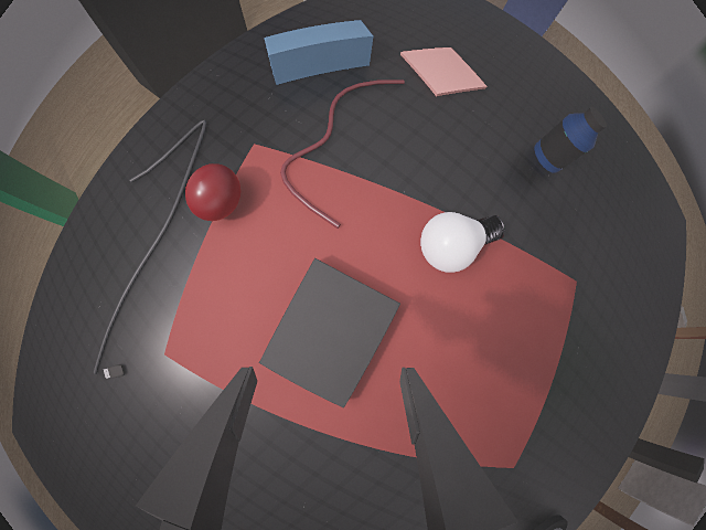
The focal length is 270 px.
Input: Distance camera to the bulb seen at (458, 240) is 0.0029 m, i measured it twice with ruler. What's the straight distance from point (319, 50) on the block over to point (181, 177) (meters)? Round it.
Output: Around 0.23 m, point to point.
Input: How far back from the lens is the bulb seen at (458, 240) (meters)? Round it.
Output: Roughly 0.21 m. The 0.0029 m figure must have the wrong number or unit.
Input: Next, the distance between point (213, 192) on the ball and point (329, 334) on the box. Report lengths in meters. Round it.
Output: About 0.16 m.
